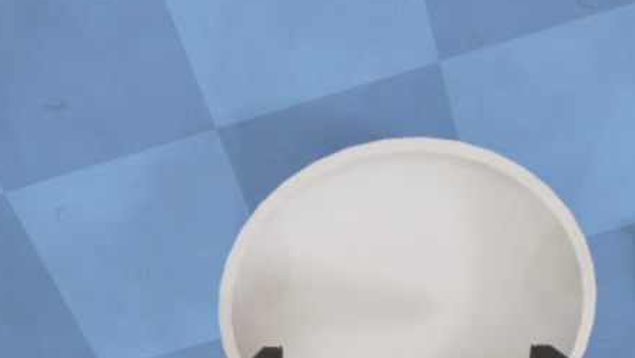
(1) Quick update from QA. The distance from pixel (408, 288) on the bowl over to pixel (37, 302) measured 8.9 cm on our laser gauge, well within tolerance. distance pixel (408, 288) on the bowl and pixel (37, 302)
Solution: 8.9 cm.
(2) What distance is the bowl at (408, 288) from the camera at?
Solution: Approx. 12 cm.
